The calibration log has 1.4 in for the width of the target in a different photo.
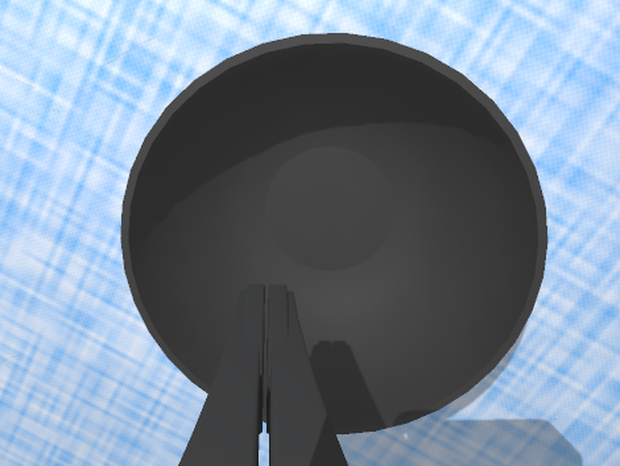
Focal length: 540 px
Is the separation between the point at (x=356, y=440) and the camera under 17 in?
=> Yes.
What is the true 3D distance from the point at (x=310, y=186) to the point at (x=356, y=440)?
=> Around 5.6 in, point to point.
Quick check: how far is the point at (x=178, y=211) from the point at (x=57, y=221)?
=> ~3.2 in
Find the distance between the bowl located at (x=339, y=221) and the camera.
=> It's about 9.8 in away.
